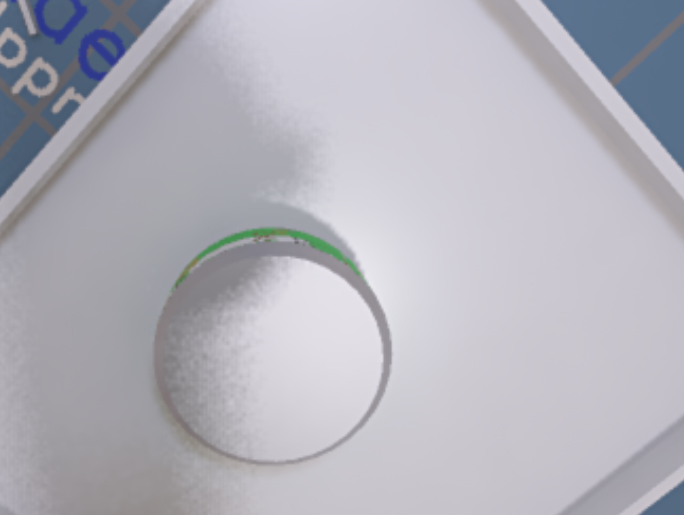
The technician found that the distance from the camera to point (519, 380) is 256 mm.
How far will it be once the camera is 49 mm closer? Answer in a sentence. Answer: That comes to 207 mm.
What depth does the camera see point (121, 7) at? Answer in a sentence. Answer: The camera depth at point (121, 7) is 212 mm.
